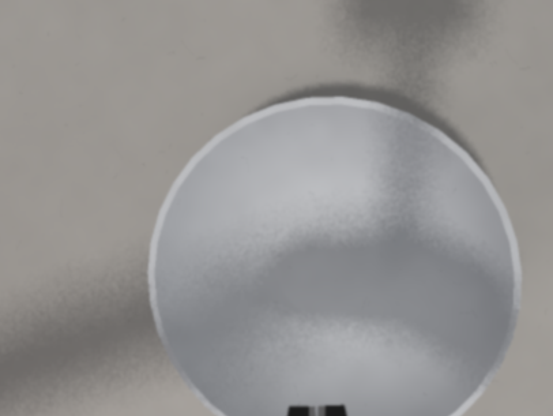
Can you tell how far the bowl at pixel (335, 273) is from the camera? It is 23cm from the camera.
23cm
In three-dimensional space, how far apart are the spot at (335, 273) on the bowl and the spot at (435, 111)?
about 8.4cm
